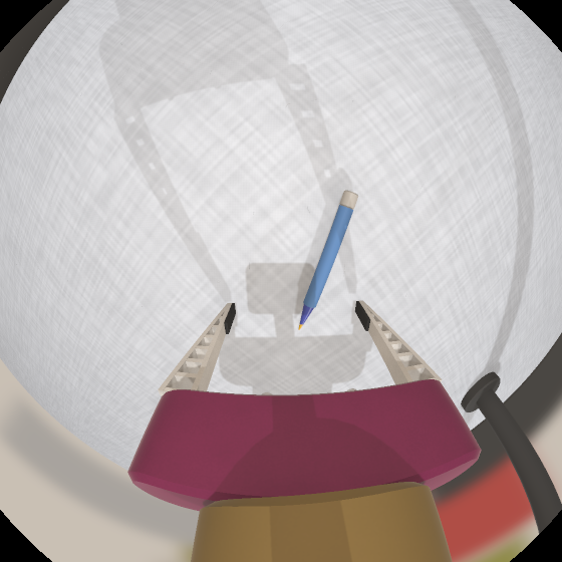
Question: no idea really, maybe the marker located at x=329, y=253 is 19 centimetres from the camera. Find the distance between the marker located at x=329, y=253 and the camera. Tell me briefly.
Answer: Roughly 15.8 centimetres.

